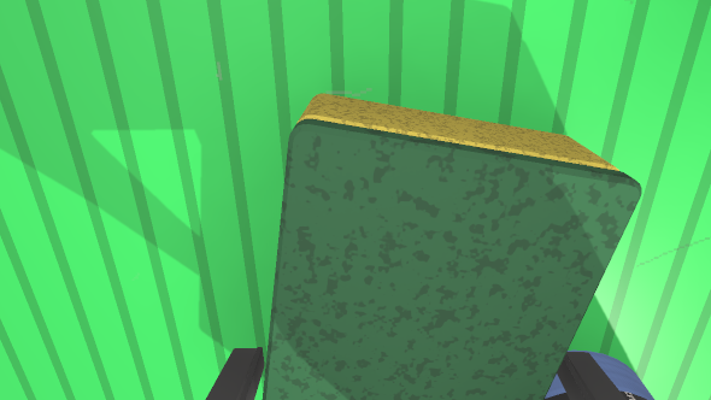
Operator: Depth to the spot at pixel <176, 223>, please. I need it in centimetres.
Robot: 11.9 centimeters
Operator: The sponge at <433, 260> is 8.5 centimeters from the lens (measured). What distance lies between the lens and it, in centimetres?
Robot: 8.5 centimeters
